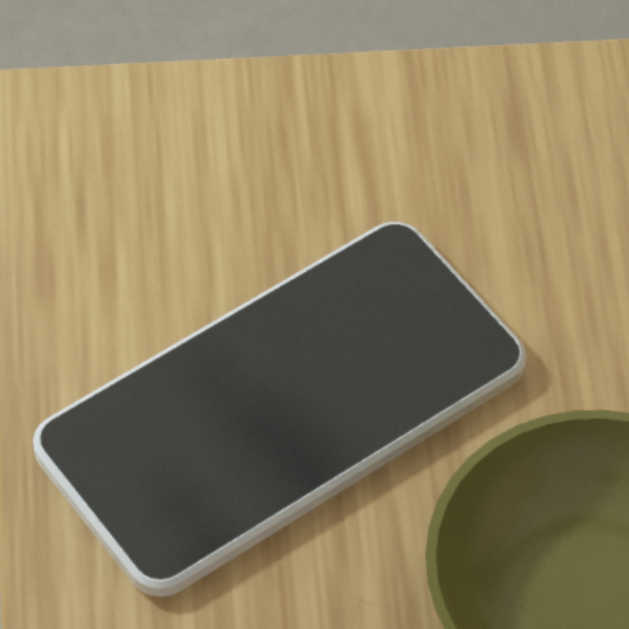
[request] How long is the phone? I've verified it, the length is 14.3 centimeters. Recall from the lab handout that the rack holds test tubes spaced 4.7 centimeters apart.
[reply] It's 14.3 centimeters long.
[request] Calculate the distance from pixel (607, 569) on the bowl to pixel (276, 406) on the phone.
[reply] It comes to 11 centimeters.
